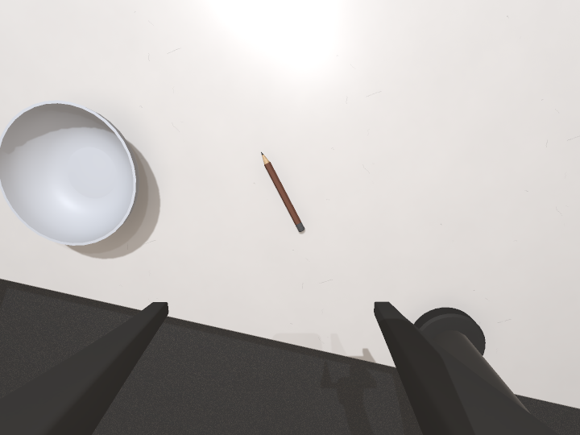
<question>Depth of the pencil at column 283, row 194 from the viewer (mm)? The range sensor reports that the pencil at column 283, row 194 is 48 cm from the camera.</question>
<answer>480 mm.</answer>
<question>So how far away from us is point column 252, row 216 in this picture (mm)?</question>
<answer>Approx. 499 mm.</answer>
